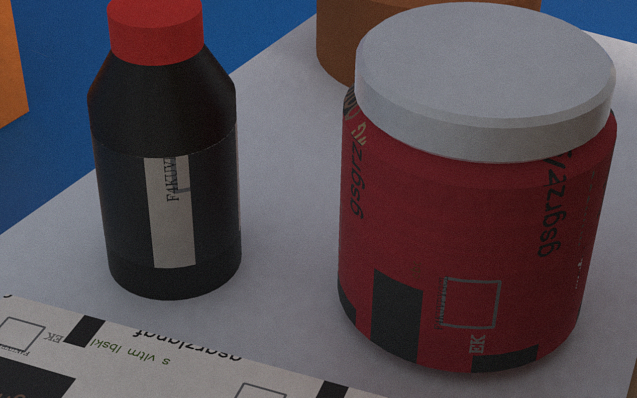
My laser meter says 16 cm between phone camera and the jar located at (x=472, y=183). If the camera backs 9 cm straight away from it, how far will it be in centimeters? 25 cm
